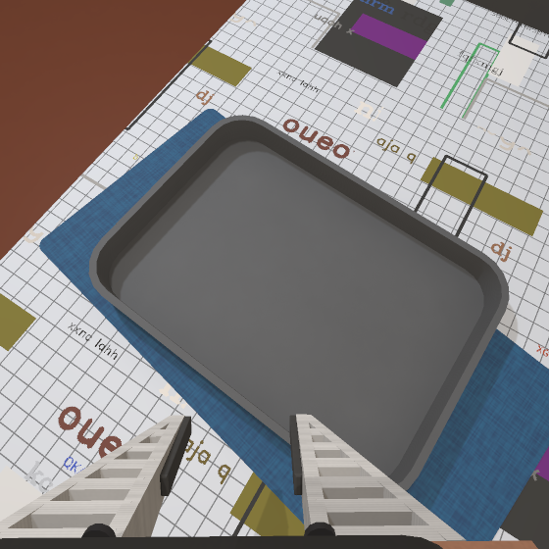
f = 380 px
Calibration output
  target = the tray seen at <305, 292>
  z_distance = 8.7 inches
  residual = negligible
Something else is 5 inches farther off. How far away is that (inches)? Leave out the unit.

13.7

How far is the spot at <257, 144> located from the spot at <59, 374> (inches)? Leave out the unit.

7.3

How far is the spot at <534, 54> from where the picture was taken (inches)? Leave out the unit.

11.5

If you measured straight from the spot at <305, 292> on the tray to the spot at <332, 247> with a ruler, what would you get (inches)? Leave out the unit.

1.3

